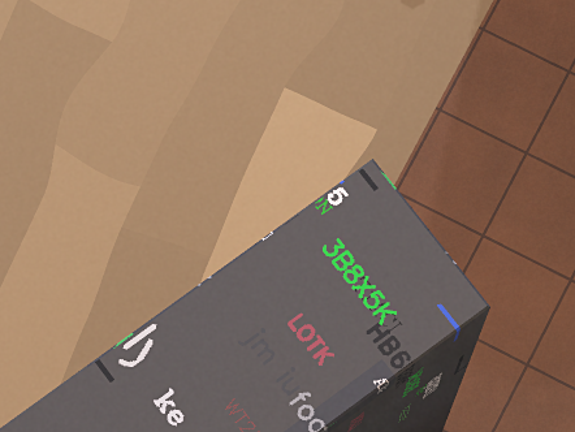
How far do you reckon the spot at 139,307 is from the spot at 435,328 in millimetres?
240 millimetres
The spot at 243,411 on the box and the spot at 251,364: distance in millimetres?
15 millimetres
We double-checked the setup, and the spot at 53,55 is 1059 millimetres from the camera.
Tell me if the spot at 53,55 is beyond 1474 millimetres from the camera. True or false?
False
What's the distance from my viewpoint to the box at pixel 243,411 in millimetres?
793 millimetres
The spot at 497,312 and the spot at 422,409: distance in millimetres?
128 millimetres
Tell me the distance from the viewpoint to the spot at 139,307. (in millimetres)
1030 millimetres
